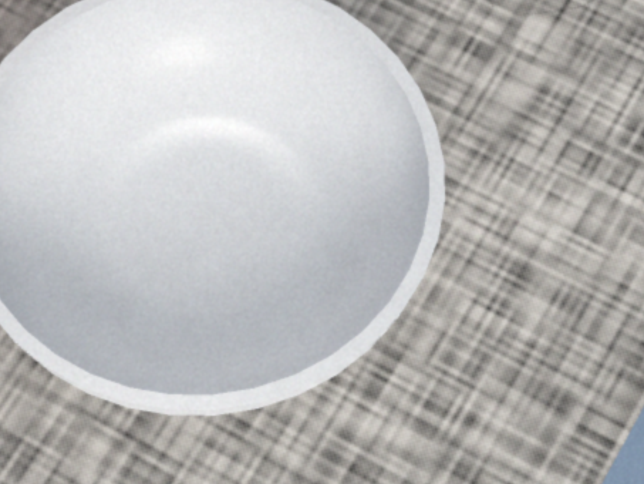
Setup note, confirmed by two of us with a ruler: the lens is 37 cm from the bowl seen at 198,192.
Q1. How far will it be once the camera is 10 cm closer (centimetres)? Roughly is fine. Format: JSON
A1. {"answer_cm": 27}

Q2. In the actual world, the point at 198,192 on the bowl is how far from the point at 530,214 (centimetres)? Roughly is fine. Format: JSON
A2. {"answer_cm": 6}

